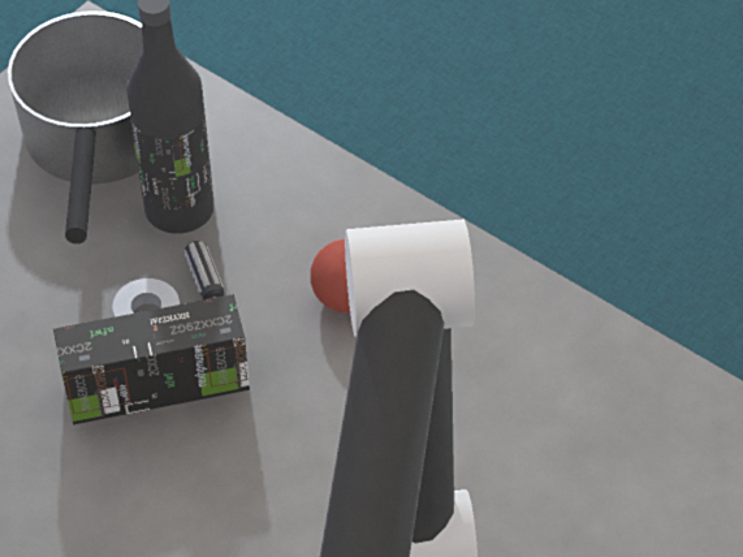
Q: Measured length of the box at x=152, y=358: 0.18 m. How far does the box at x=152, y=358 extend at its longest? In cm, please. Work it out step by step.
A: Physical size ≈ 18.0 cm, as given
There's nothing to calculate: the length is 18.0 cm.
